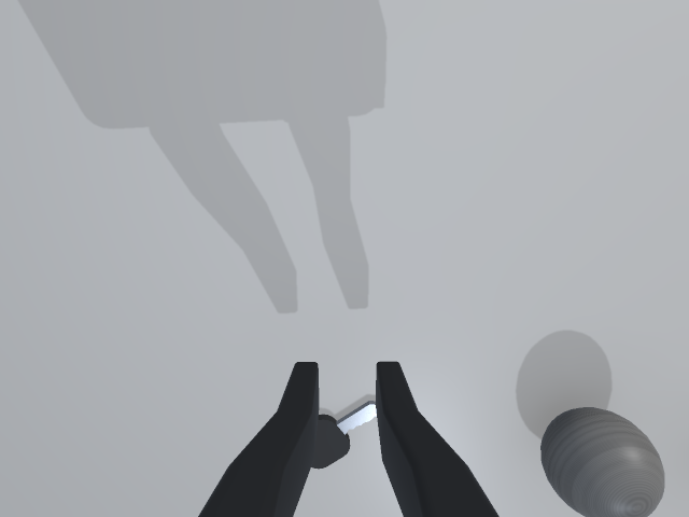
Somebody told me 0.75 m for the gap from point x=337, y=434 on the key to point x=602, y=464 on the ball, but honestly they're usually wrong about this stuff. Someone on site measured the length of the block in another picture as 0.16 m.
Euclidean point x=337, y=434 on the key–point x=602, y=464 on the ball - 0.103 m.
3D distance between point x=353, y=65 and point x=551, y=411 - 0.171 m.
